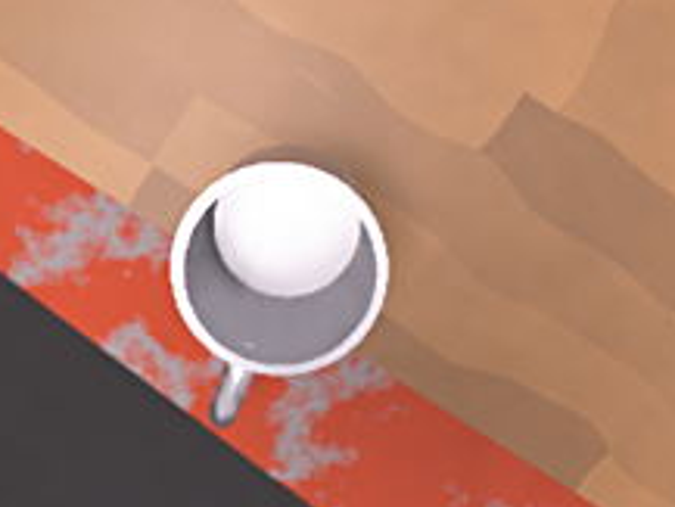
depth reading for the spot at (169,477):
1250 mm
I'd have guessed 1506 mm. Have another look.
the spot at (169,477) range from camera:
1250 mm
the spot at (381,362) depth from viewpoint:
393 mm
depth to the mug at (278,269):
380 mm
